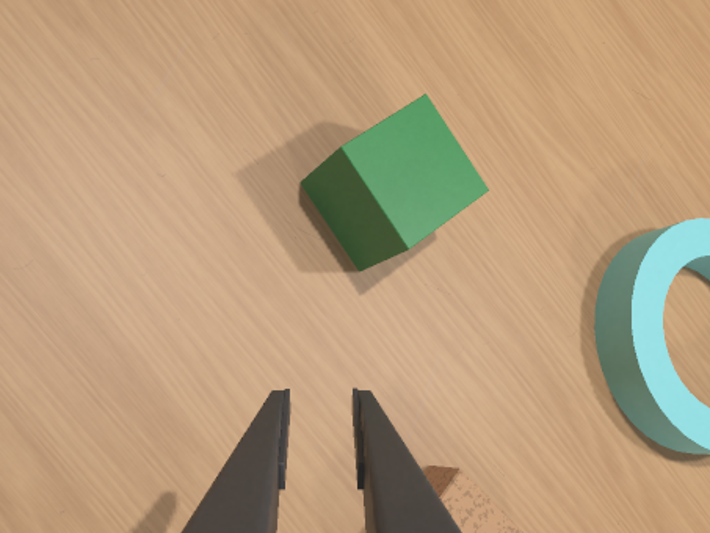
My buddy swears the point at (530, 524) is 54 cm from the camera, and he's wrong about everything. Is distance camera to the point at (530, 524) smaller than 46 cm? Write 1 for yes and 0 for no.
1
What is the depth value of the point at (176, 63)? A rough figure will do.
It's roughly 30 cm from the lens.
